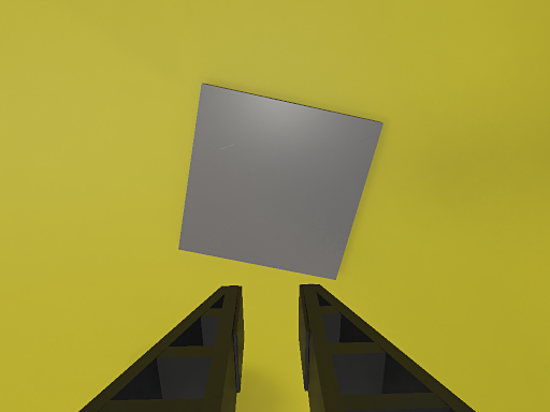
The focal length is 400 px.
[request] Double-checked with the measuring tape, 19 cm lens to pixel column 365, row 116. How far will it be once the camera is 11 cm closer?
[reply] 8 cm.
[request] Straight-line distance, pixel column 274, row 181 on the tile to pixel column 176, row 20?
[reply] 8.5 cm.
